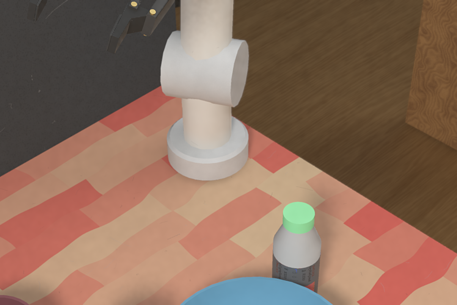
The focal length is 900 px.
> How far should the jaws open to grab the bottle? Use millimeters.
45
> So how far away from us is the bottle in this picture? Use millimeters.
857
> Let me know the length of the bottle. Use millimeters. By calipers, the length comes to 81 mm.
81
